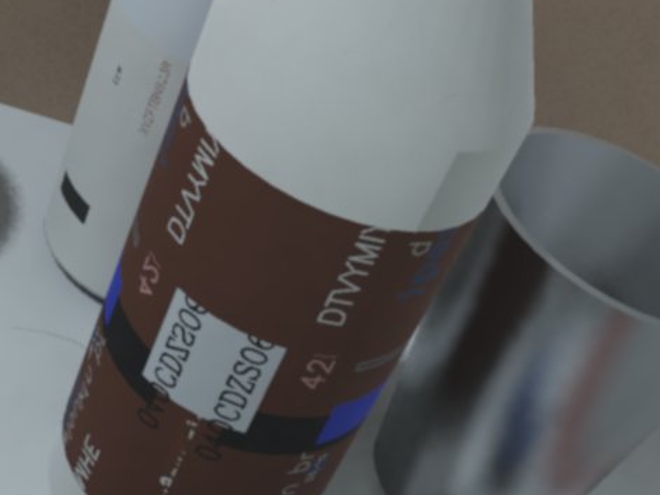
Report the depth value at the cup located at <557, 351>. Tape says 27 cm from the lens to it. 27 cm.
